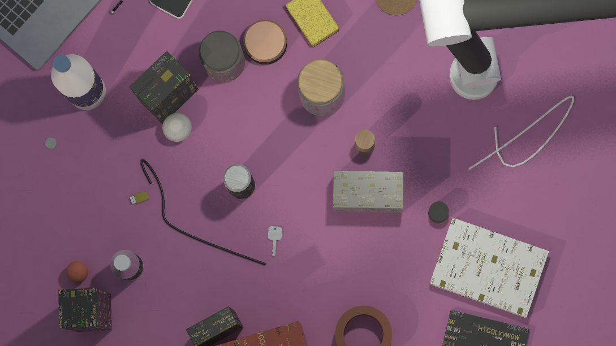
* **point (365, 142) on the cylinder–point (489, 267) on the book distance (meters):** 0.34
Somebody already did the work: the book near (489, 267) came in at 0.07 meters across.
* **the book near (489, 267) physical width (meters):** 0.07
